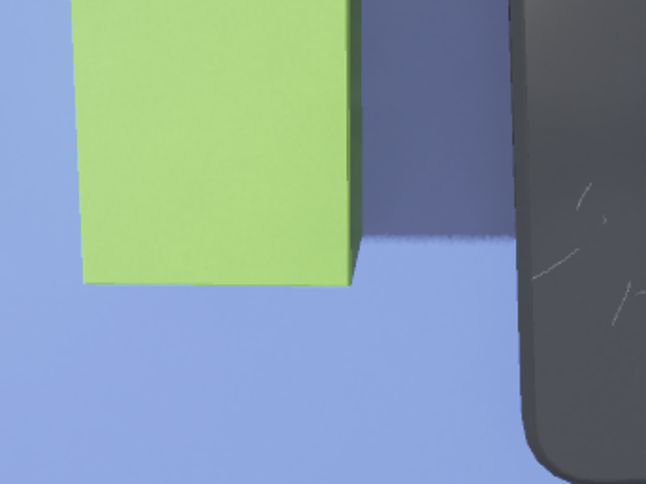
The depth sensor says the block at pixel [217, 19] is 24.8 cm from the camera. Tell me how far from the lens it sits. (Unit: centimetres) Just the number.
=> 24.8
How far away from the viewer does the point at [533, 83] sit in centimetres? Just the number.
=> 27.4
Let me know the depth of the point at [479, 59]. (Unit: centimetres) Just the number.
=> 28.4
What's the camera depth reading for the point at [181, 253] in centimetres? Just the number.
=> 25.9
